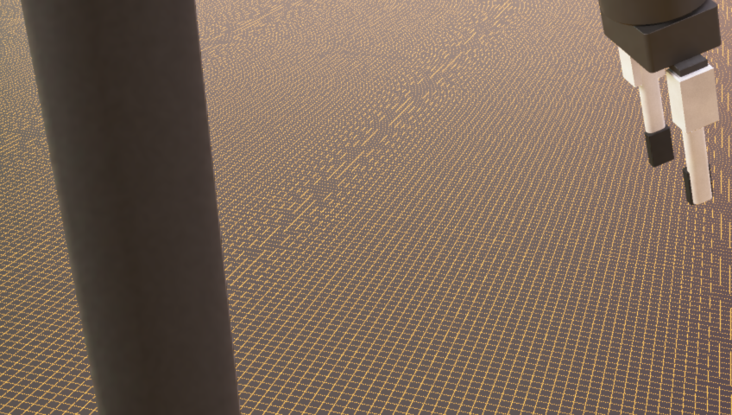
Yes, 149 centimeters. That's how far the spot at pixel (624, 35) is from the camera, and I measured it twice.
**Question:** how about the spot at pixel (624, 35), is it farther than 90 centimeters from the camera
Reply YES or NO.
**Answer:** YES

